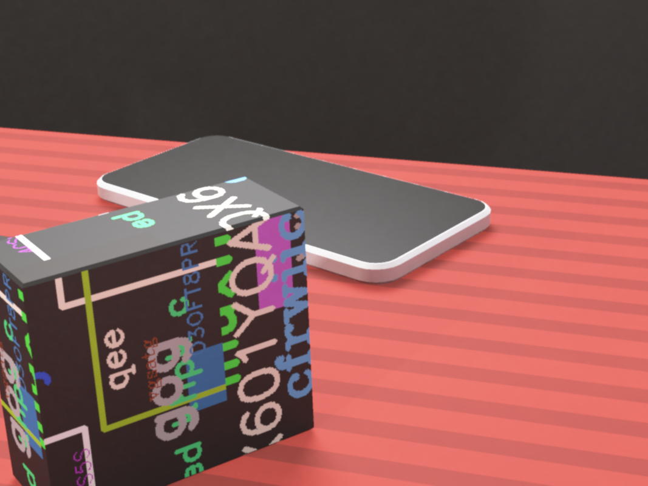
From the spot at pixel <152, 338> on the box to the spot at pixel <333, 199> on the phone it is 19.3 cm.
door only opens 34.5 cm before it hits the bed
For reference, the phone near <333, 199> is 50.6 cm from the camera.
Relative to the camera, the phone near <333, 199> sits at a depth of 50.6 cm.
